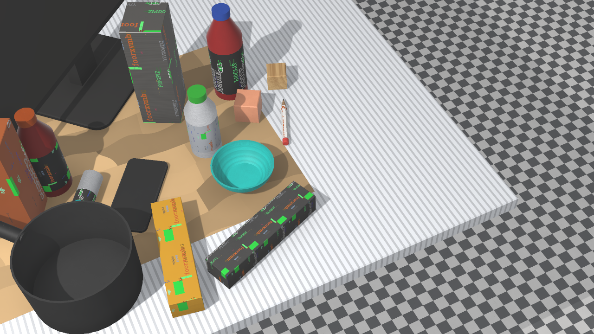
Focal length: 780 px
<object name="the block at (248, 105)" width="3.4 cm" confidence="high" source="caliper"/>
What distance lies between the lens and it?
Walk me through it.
Physical size ~ 3.4 cm (given)
Opposite edges: (234, 105), (261, 106)
Size in pixels = sqrt((261 - 234)**2 + (106 - 105)**2) = 27 px
Depth = focal length * physical size / size in pixels = 780 * 3.4 / 27 = 98.2 cm
